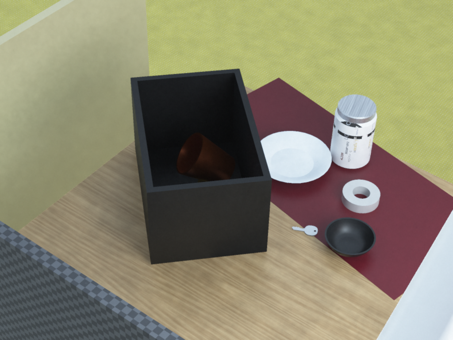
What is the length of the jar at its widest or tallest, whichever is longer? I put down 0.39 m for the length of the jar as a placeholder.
0.14 m

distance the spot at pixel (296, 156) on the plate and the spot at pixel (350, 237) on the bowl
0.22 m

